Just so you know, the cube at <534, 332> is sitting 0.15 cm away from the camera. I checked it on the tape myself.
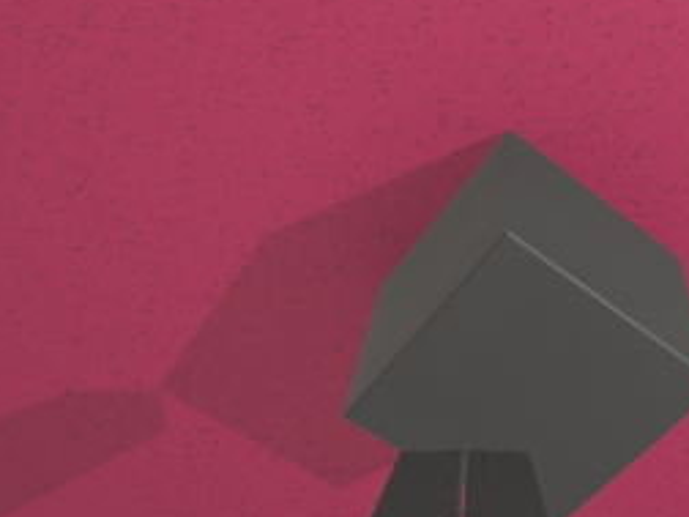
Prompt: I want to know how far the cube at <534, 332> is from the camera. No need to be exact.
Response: I think there's been a mix-up: it looks like 0.15 m, not 0.15 cm.

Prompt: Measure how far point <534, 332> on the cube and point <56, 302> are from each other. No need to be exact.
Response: 0.13 m

